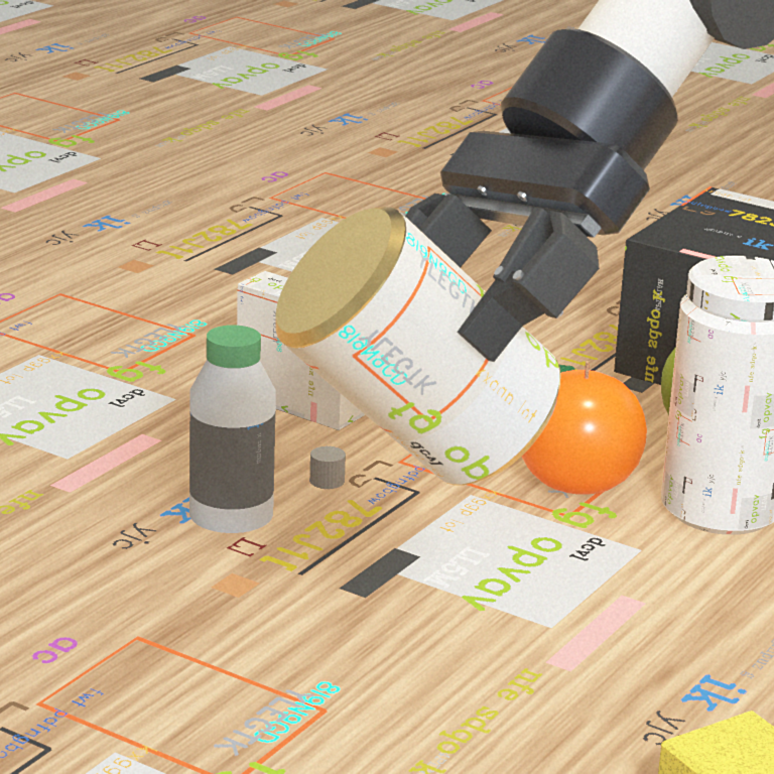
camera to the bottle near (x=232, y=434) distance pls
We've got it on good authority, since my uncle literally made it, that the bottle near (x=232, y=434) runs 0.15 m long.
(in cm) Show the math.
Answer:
Real size = 15.0 cm, as given
Edge pixels: (232, 325), (232, 532)
Apparent size = 532 - 325 = 207 px
Focal length ≈ 2250 px
Depth = focal length × real size / apparent size = 2250 × 15.0 / 207 = 163.0 cm
